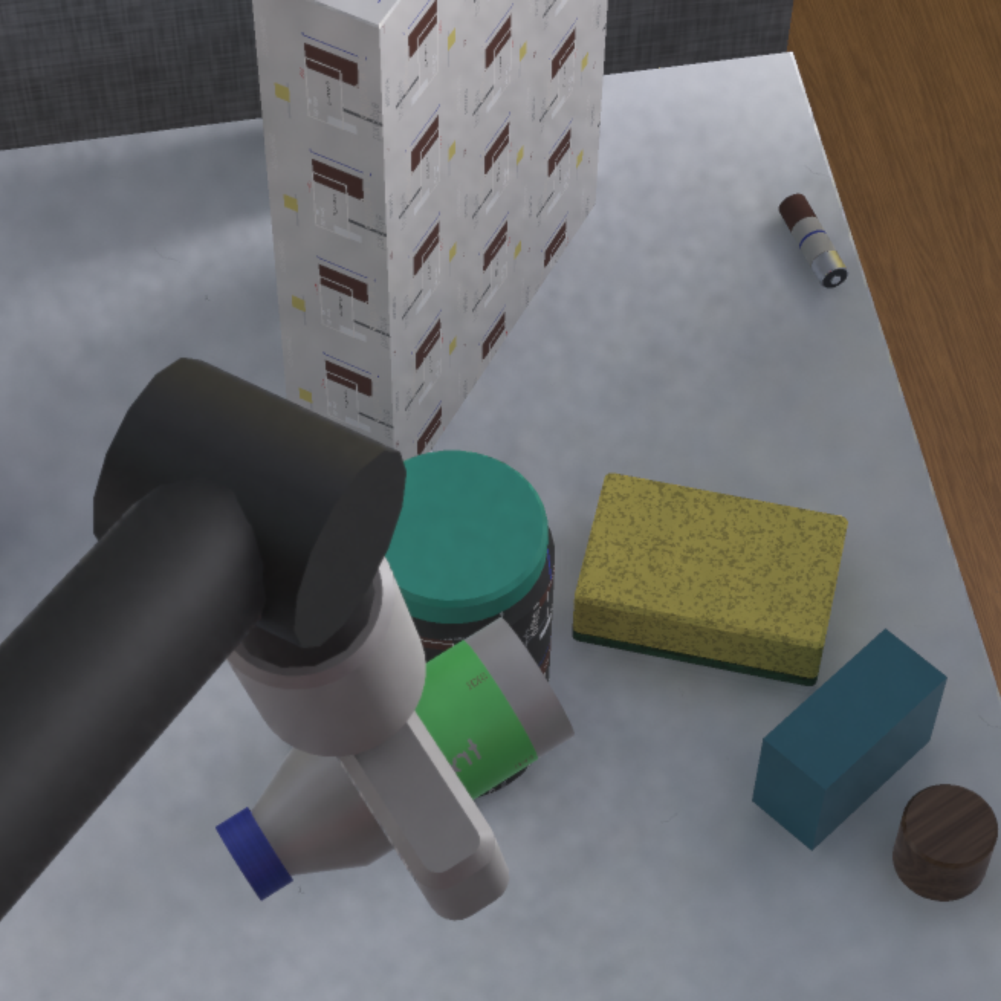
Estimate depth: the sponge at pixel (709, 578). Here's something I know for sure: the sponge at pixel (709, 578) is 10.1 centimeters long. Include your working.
Real size = 10.1 cm (as stated)
Edge pixels: (585, 554), (831, 602)
Size in pixels = √((831 - 585)² + (602 - 554)²) = 251 px
Focal length ≈ 2790 px
Depth = focal length × real size / size in pixels = 2790 × 10.1 / 251 = 112.3 cm
